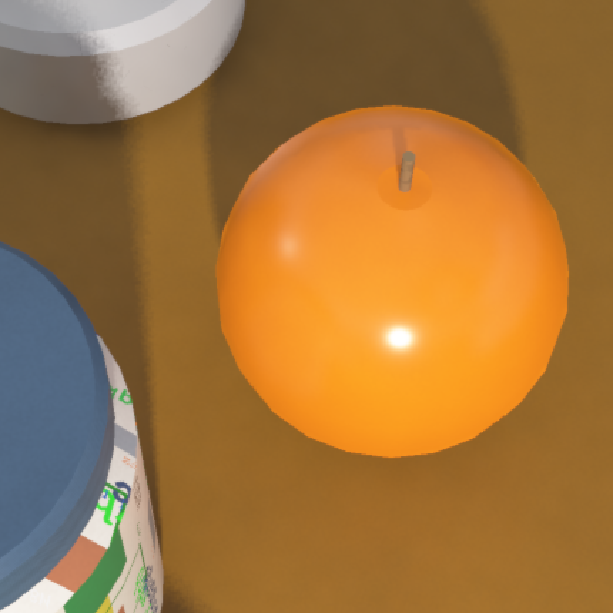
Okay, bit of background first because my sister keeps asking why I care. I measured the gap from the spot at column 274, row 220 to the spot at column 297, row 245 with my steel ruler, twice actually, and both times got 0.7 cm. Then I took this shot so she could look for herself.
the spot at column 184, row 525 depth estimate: 24.3 cm.
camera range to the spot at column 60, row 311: 17.8 cm.
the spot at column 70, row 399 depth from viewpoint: 17.2 cm.
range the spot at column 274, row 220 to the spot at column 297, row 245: 0.7 cm.
